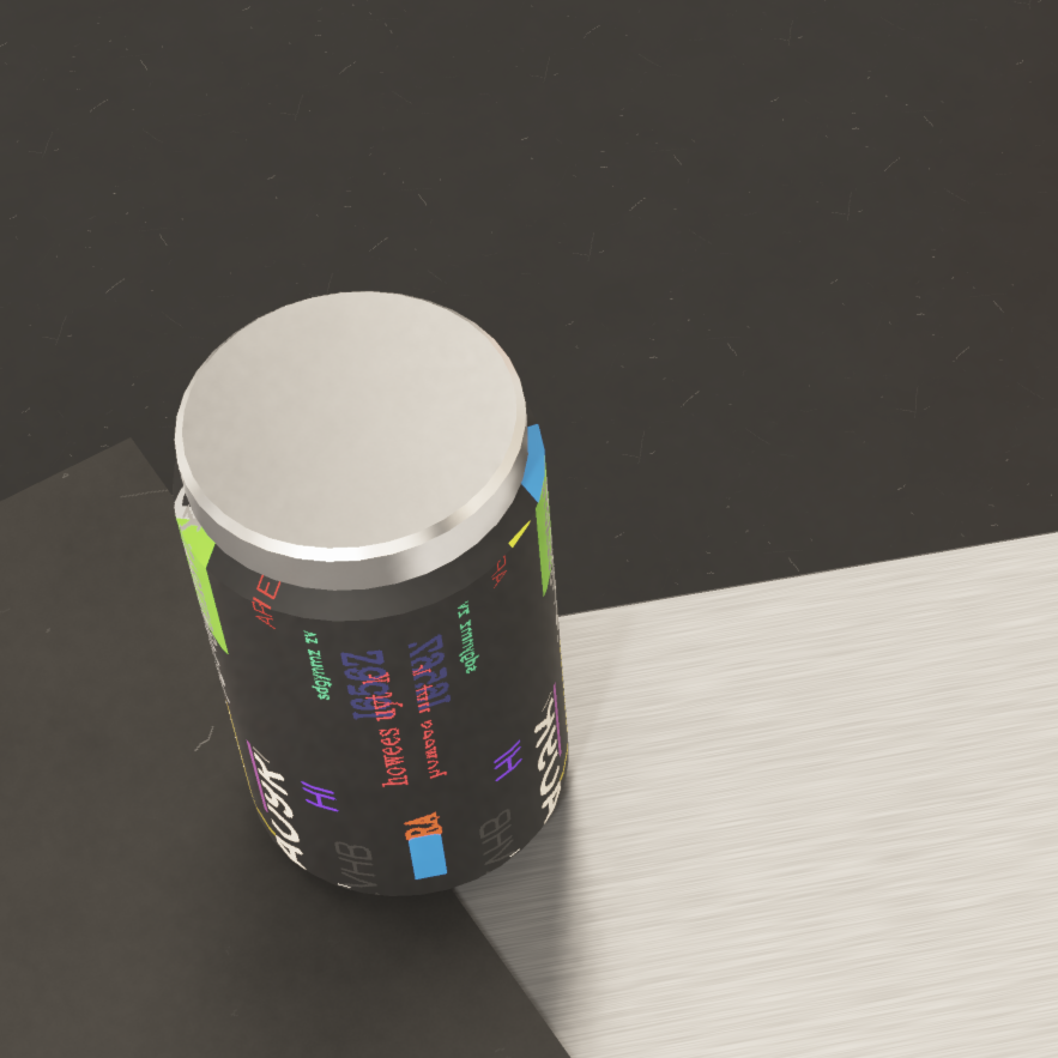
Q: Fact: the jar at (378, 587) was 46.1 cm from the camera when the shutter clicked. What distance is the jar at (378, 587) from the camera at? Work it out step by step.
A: Distance: about 46.1 cm, as given
There's nothing to calculate: the depth is 46.1 cm.
